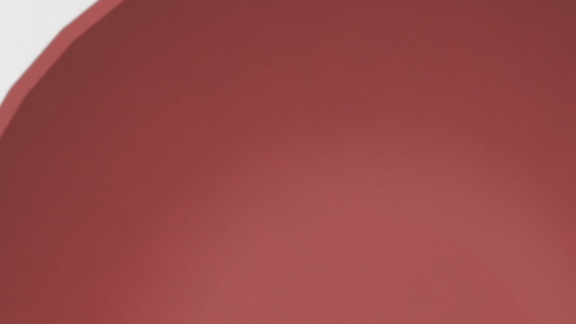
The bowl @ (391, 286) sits 0.49 m from the camera.
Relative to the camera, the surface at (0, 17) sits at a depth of 0.5 m.
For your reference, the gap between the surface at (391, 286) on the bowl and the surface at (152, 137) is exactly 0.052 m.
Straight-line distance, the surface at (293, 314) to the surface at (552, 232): 0.05 m.
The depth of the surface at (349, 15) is 0.463 m.
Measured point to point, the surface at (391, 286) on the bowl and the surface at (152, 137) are 0.052 m apart.
